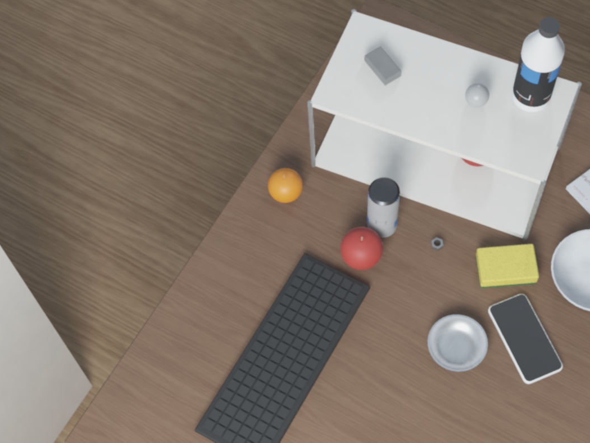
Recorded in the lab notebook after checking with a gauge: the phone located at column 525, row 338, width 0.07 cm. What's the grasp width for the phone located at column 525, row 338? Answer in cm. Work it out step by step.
0.07 cm can't be right, so I'll go by the picture.
Distance from the camera ≈ 192.0 cm
Opposite edges: (507, 348), (543, 329)
Span in pixels = √((543 − 507)² + (348 − 329)²) = 41 px
Focal length ≈ 1140 px
Real span = distance from the camera × span in pixels / focal length = 192.0 × 41 / 1140 = 6.9 cm
